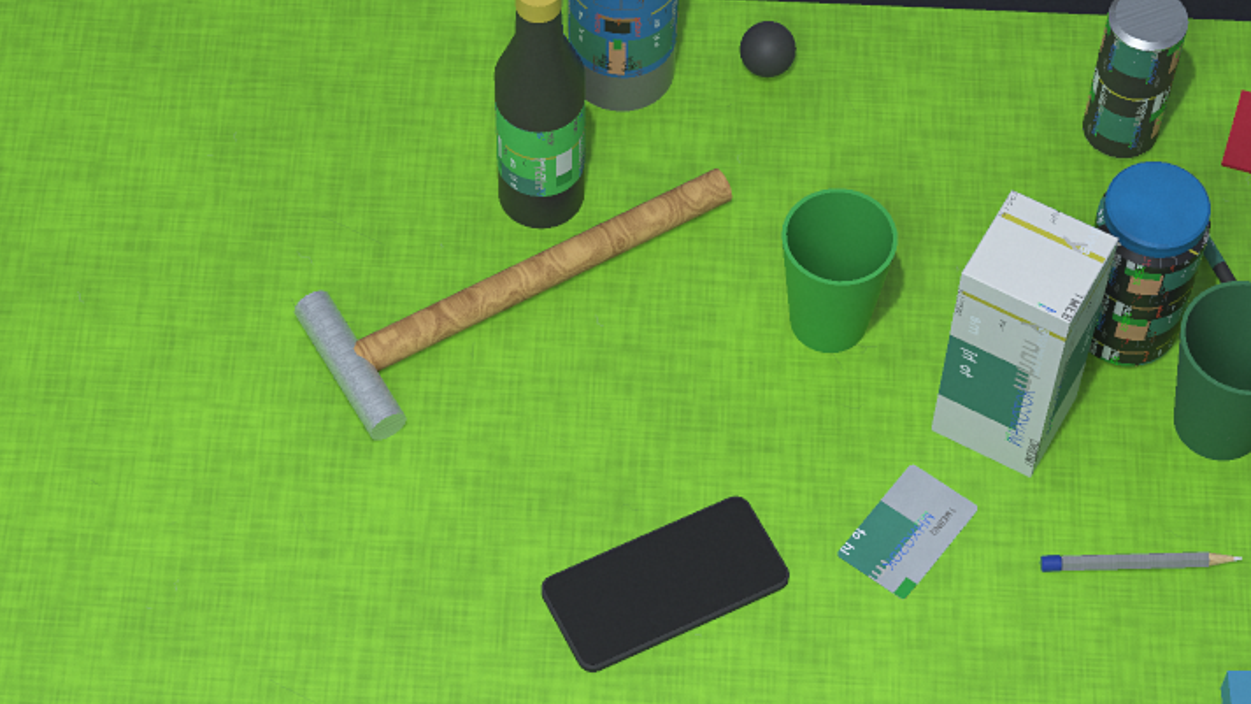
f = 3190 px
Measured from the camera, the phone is 2.05 m away.
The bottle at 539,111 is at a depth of 2.08 m.
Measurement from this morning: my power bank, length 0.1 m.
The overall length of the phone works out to 0.15 m.
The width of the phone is 0.07 m.
